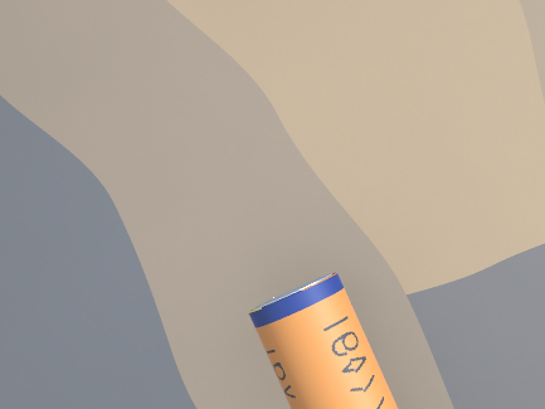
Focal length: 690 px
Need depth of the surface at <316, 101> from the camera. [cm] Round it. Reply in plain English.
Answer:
The surface at <316, 101> sits 14 centimeters from the camera.
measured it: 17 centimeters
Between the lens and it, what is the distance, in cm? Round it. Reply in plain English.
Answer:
The depth of the surface at <316, 101> is 17 centimeters.
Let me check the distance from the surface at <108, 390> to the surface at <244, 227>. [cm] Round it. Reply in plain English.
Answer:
From the surface at <108, 390> to the surface at <244, 227> it is 6 centimeters.
